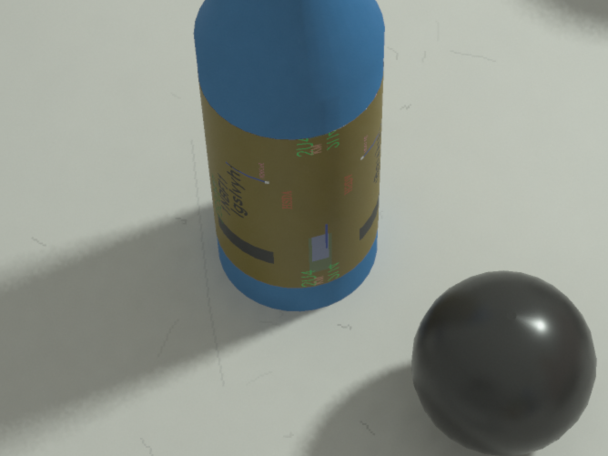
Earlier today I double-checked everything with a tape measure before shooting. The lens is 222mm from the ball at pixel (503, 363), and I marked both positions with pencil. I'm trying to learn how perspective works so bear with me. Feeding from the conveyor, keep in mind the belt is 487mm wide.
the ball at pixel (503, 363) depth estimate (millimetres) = 222
